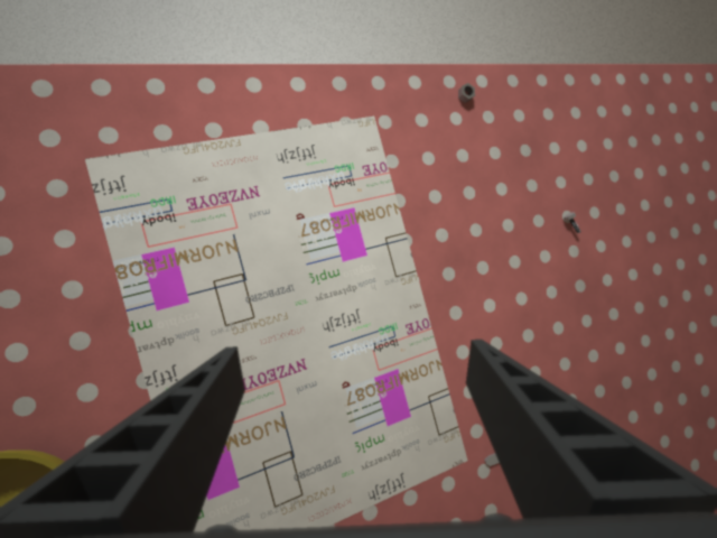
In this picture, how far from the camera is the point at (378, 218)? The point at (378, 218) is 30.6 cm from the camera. 30.6 cm.
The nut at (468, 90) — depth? 33.6 cm.
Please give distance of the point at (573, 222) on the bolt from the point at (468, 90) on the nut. 18.4 cm.
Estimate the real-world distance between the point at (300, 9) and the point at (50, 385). 155.6 cm.
